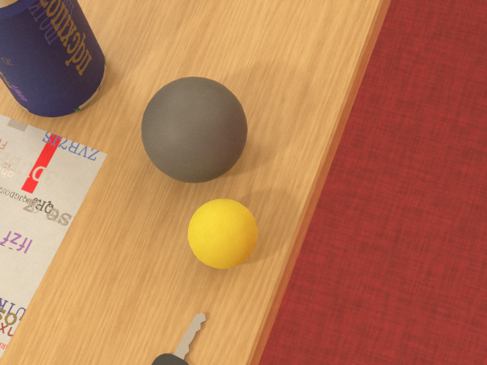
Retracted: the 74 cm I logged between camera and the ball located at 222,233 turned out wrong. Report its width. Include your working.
Depth: about 63.4 cm
Endpoints: (191, 249), (254, 218)
Size in pixels = sqrt((254 - 191)^2 + (249 - 218)^2) = 70 px
Focal length: about 1060 px
Real size = depth * size in pixels / focal length = 63.4 * 70 / 1060 = 4.2 cm
